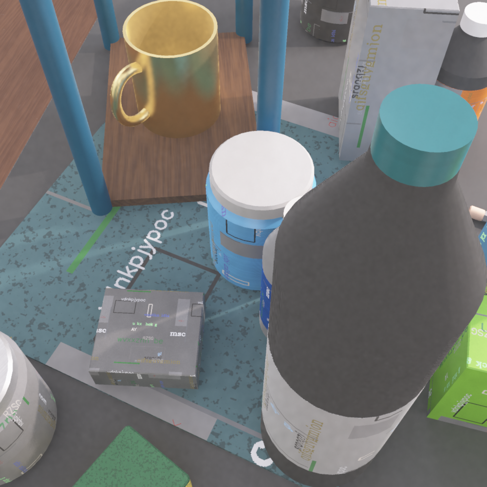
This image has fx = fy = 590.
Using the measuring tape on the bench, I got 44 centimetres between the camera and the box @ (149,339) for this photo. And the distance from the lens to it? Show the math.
Depth: about 44.0 cm (as stated)
No estimate is needed, so the answer is 44.0 cm.
